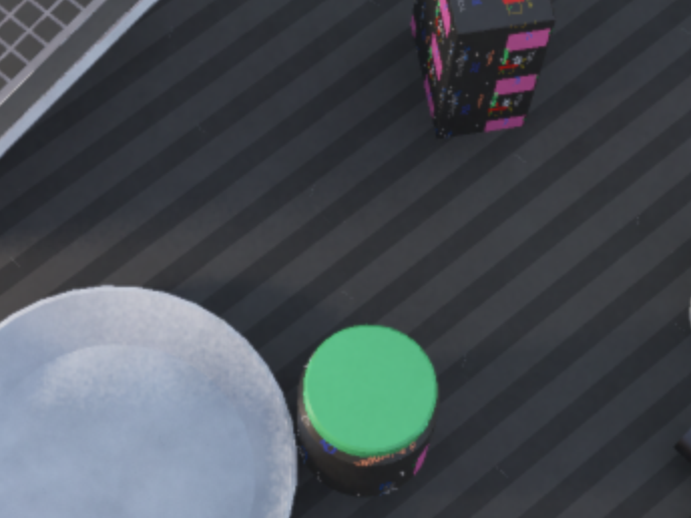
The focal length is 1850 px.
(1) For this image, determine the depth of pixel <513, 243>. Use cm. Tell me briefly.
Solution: Somewhere near 128.4 cm.
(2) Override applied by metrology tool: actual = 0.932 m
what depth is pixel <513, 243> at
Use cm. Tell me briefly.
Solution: 93.2 cm.
